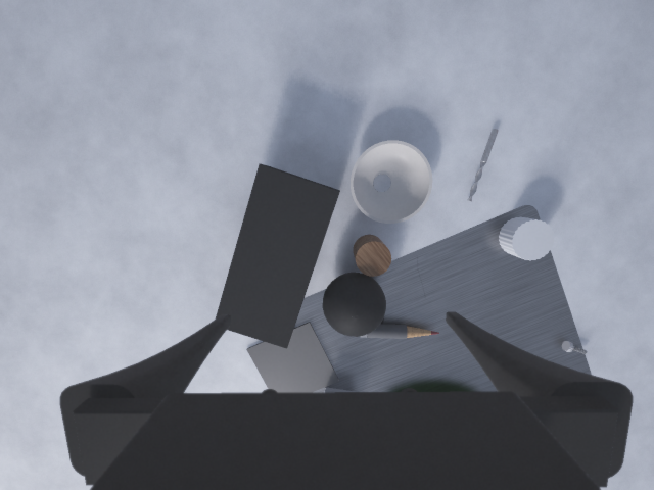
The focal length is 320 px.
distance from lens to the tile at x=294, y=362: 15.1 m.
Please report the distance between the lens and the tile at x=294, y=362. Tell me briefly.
15.1 m can't be right. It looks like about 15.1 inches.
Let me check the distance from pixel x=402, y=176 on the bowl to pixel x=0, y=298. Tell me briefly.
Just about 19.3 inches.
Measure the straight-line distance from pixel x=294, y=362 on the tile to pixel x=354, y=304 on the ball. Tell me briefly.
I get 5.3 inches.
